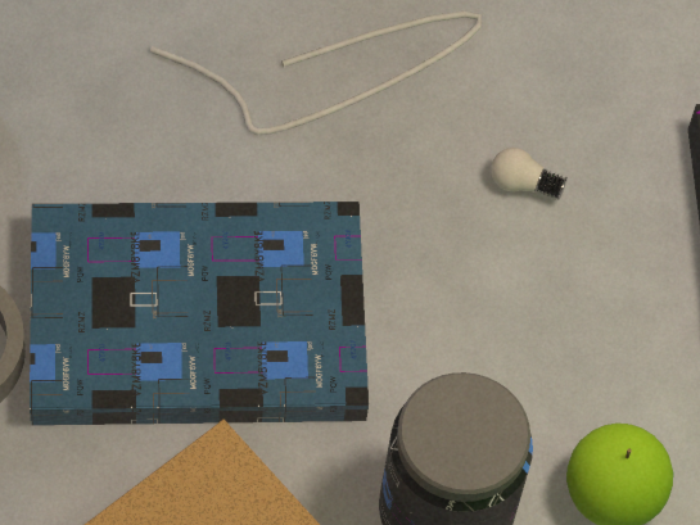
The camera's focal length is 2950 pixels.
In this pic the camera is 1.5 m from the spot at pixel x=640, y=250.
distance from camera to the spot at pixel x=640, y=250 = 1.5 m
